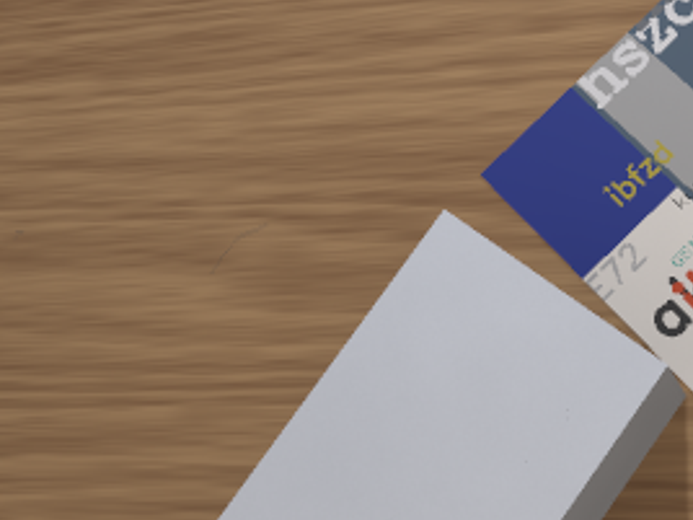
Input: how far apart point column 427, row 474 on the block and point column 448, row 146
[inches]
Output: 4
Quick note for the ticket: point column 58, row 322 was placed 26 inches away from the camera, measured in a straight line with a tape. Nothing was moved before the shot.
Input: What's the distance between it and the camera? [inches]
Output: 26
